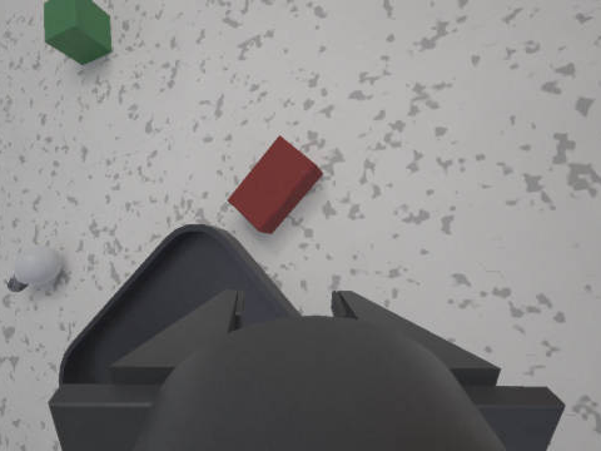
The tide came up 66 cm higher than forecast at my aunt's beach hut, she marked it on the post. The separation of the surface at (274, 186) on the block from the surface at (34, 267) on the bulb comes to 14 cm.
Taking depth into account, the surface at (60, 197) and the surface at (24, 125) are 6 cm apart.
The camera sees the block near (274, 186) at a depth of 13 cm.
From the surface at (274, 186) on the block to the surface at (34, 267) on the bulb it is 14 cm.
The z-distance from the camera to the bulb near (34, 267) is 16 cm.
